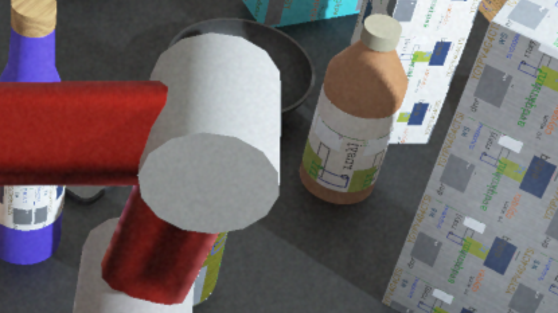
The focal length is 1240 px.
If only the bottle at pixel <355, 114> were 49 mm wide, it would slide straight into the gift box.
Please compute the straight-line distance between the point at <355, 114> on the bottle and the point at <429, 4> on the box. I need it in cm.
About 11.2 cm.
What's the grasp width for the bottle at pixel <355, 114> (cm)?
Maybe 6.4 cm.
